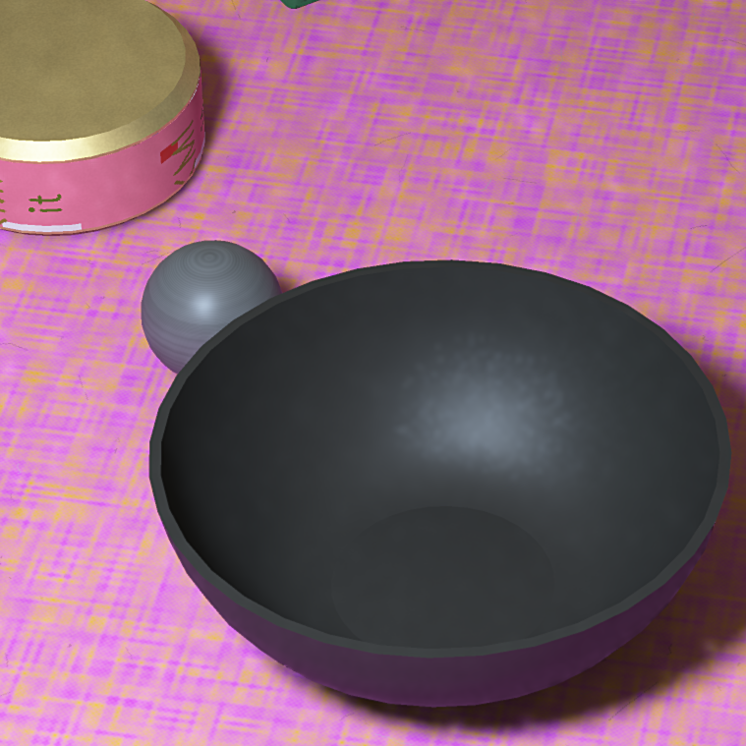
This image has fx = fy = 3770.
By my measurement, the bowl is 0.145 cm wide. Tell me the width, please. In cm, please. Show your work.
0.145 cm can't be right, so I'll go by the picture.
Distance ≈ 94.9 cm
Opposite edges: (150, 483), (727, 483)
Span in the image = 727 - 150 = 577 px
Actual span = distance * span in the image / focal length = 94.9 * 577 / 3770 = 14.5 cm
